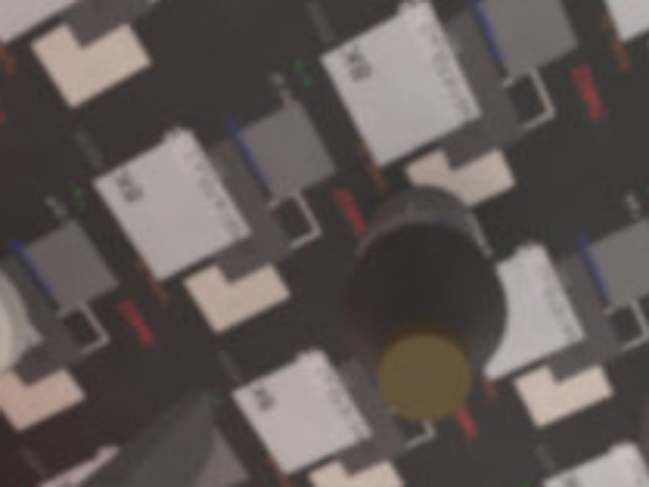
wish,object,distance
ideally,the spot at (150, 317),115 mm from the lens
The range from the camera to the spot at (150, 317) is 424 mm.
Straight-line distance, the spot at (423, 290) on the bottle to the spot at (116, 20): 265 mm.
